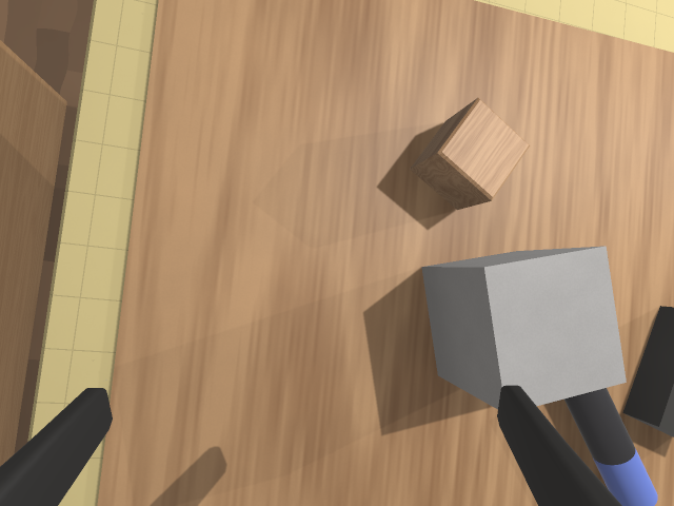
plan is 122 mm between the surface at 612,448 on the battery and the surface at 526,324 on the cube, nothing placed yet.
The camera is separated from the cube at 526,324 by 157 mm.
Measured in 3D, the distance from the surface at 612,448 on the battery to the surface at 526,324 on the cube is 109 mm.
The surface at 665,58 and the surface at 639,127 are 47 mm apart.
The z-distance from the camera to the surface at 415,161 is 207 mm.
